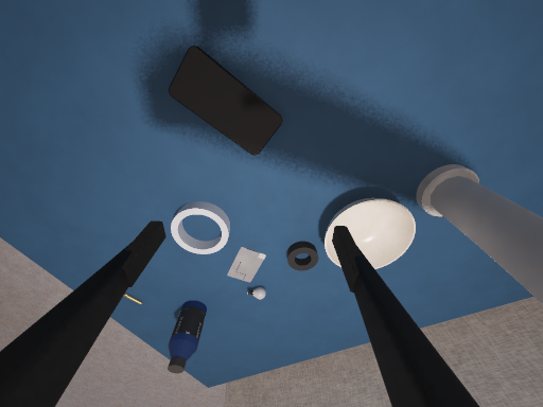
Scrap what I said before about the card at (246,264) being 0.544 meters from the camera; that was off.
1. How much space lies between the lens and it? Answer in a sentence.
The distance between the lens and the card at (246,264) is 0.473 meters.
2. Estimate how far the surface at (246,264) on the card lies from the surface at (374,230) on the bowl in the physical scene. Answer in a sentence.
The distance from the surface at (374,230) on the bowl to the surface at (246,264) on the card is 0.259 meters.
